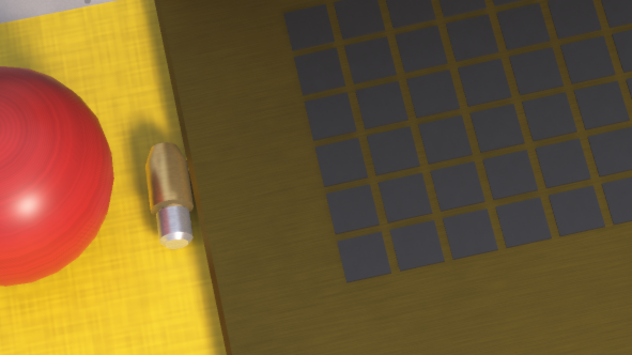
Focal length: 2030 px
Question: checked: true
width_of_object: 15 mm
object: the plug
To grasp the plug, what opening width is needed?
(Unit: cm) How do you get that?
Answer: Actual size = 1.5 cm (your figure)
Answer: 1.5 cm
